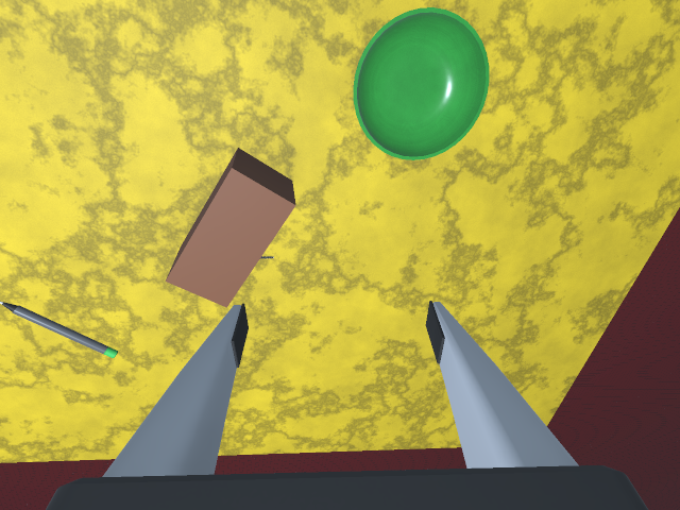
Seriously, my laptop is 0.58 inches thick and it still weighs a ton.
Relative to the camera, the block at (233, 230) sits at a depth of 12.2 inches.
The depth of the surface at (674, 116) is 15.3 inches.
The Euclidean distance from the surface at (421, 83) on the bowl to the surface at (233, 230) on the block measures 7.9 inches.
